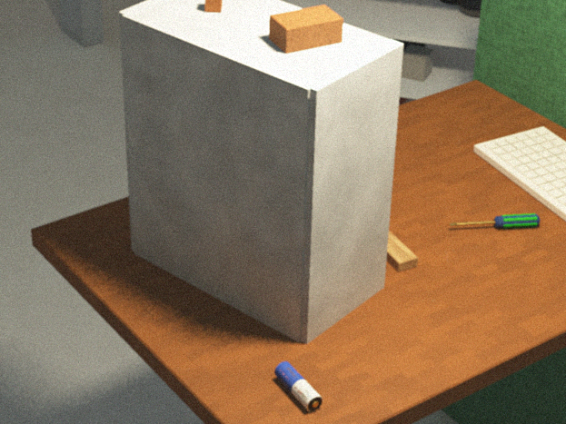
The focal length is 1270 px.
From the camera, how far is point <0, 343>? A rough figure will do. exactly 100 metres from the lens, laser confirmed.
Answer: I think there's been a mix-up: it looks like 2.7 metres, not 100 metres.
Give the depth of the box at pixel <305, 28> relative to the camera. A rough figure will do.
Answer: 1.4 metres.
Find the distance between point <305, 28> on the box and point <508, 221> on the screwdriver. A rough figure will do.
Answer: 0.5 metres.
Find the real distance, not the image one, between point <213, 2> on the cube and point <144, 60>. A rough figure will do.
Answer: 0.1 metres.
